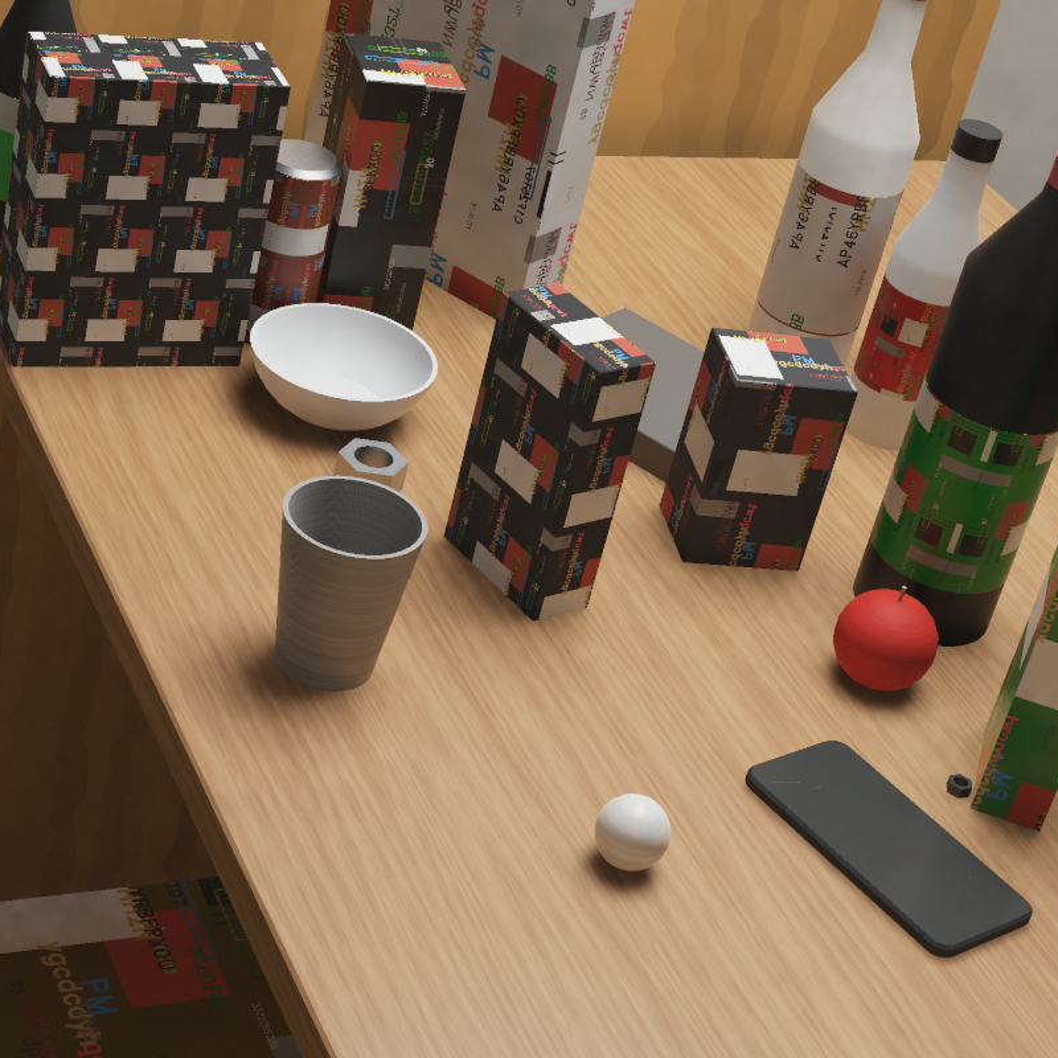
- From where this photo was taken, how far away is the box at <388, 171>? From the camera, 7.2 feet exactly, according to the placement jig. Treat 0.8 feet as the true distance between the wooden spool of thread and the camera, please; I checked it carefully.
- 7.2 feet
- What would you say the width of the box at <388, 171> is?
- Roughly 0.3 feet
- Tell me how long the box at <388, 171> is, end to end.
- Roughly 0.8 feet
